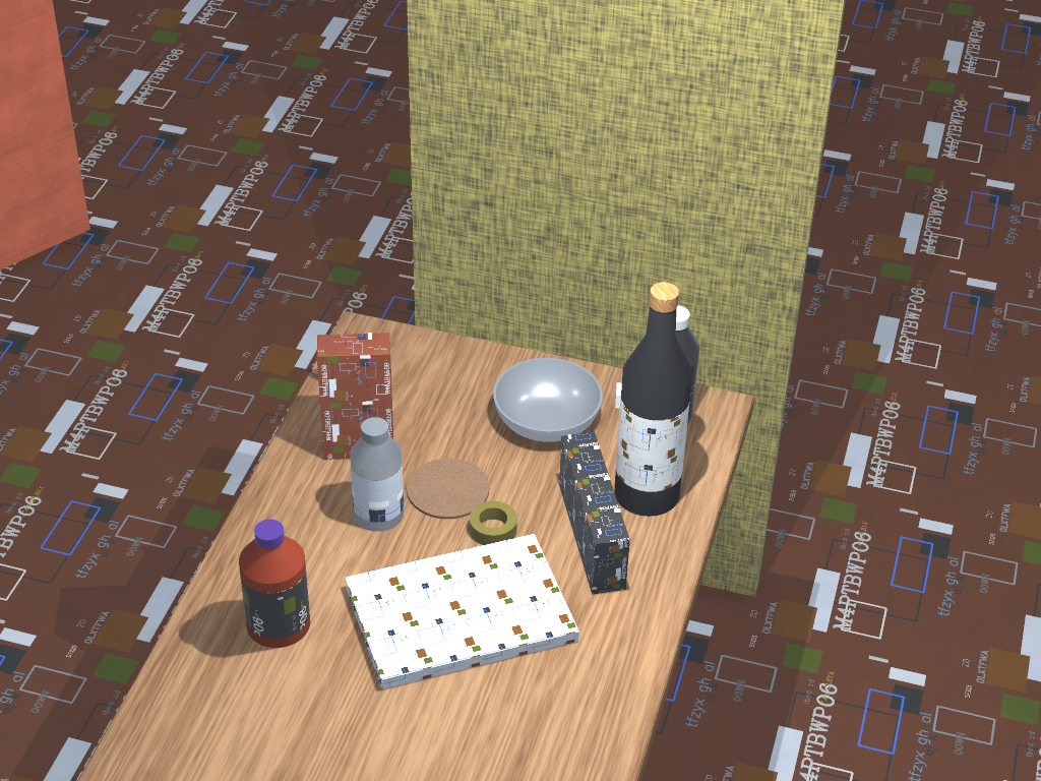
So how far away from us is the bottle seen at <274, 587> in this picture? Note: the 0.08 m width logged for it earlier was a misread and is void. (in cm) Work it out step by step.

Actual span: about 6.6 cm
Endpoints: (242, 586), (306, 580)
Apparent span = sqrt((306 - 242)^2 + (586 - 580)^2) = 64 px
Focal length: about 1940 px
Distance = focal length * actual span / apparent span = 1940 * 6.6 / 64 = 200.1 cm
